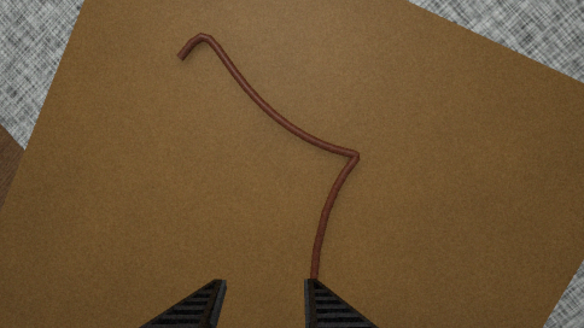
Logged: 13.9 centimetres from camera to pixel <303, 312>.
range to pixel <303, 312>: 13.9 centimetres
